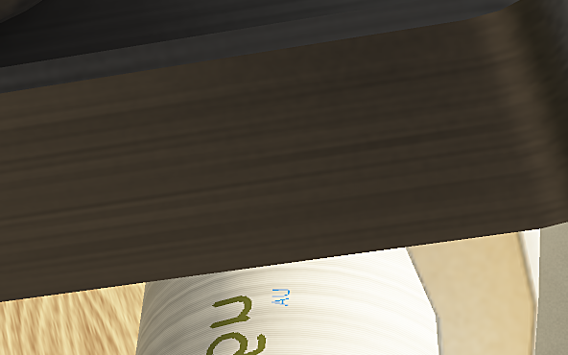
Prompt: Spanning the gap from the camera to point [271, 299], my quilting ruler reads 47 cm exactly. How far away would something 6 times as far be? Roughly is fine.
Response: 282 cm

